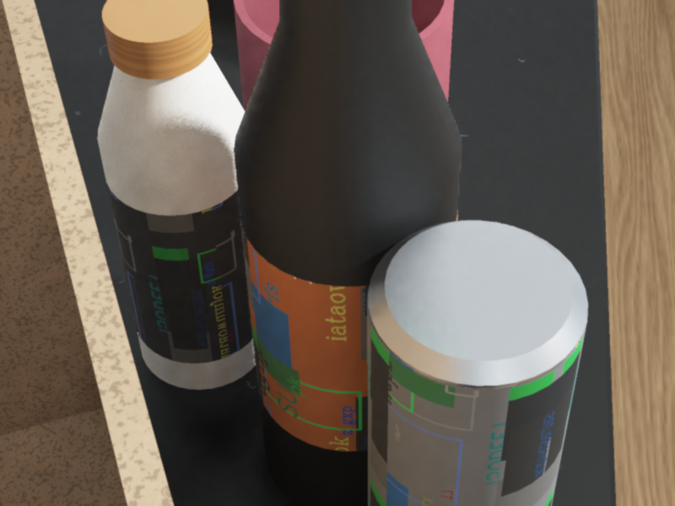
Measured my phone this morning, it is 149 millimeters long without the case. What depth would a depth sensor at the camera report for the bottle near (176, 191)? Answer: I'd say 384 millimeters.
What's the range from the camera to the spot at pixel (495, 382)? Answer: The spot at pixel (495, 382) sits about 292 millimeters away.
